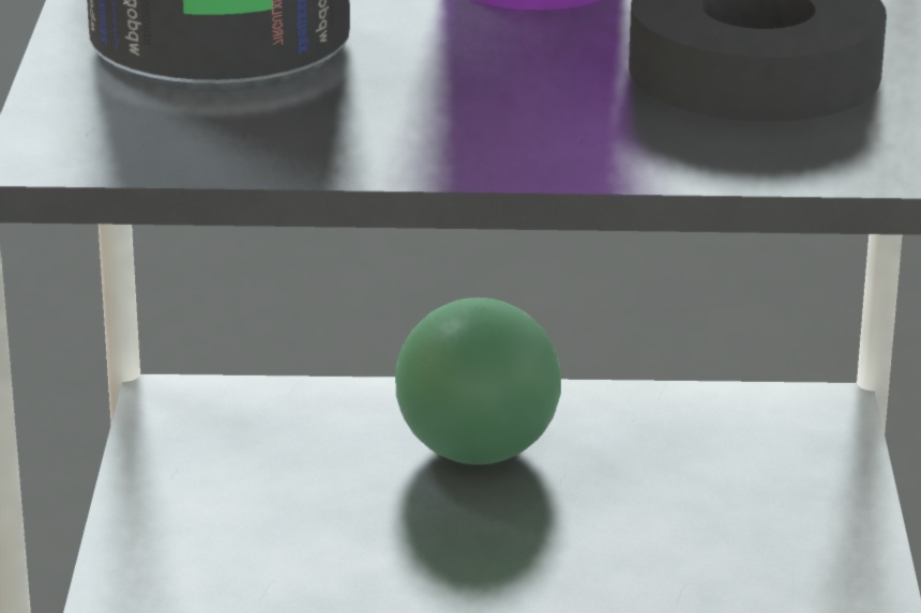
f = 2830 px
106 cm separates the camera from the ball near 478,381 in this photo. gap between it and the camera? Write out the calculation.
Depth = 106.0 cm (from the question)
There's nothing to calculate: the depth is 106.0 cm.
